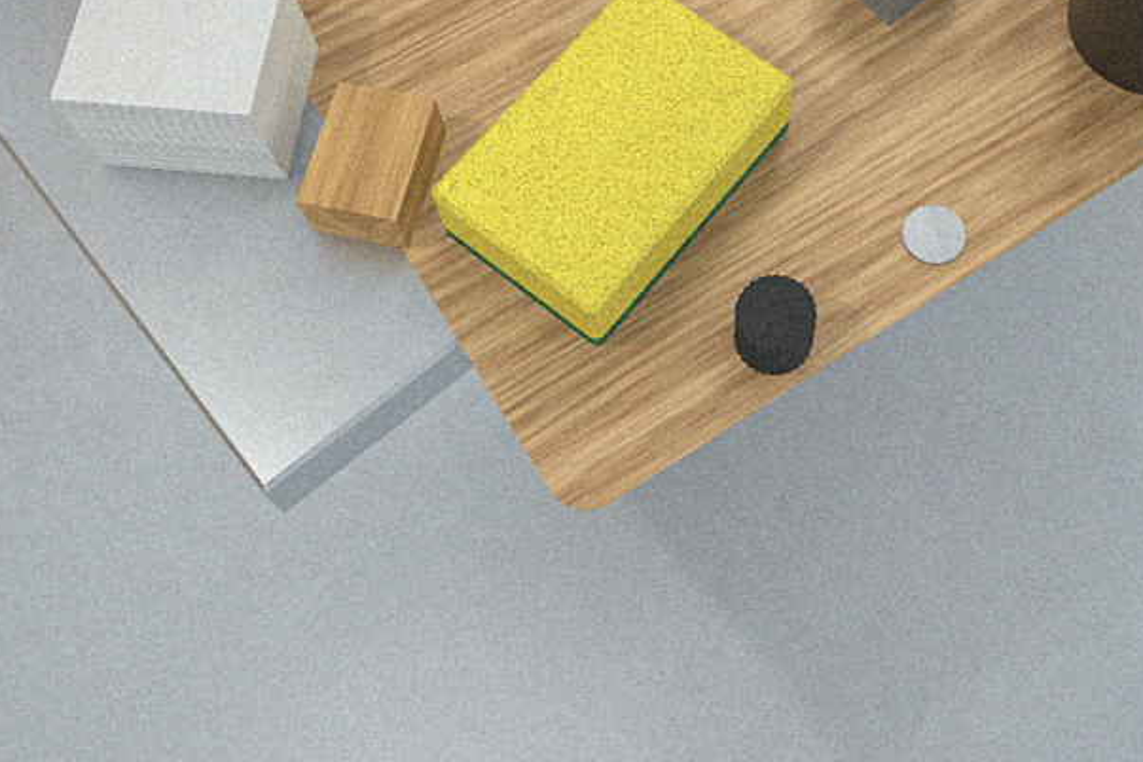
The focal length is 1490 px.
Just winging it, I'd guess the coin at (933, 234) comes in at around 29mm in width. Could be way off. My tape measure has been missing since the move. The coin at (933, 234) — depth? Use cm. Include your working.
Actual size: about 2.2 cm
Endpoints: (903, 235), (965, 235)
Size in the image = 965 - 903 = 62 px
Depth = focal length * actual size / size in the image = 1490 * 2.2 / 62 = 52.9 cm
